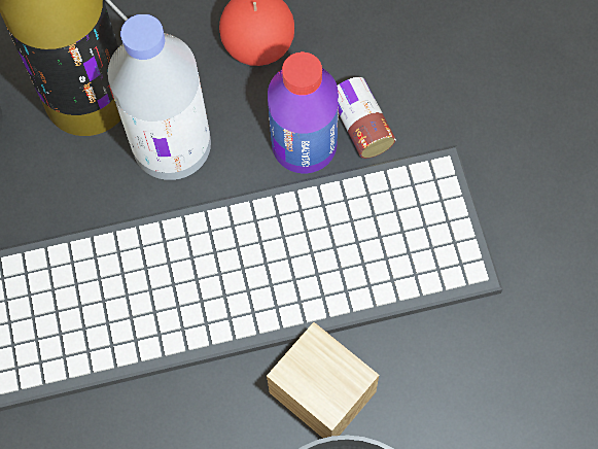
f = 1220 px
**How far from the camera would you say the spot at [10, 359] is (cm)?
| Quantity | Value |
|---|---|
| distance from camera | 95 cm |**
The camera is 95 cm from the spot at [10, 359].

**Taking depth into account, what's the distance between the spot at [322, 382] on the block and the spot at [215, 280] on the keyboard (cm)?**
I get 13.1 cm.

